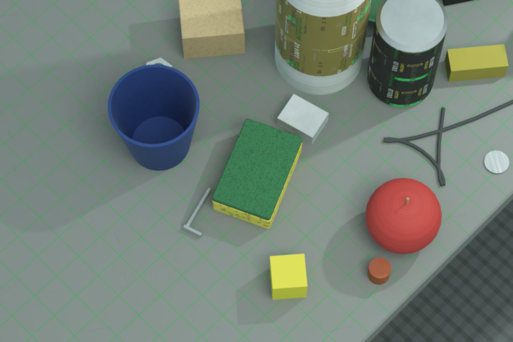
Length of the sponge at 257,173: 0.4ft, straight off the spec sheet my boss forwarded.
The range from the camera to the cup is 5.8ft.
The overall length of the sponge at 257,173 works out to 0.4ft.
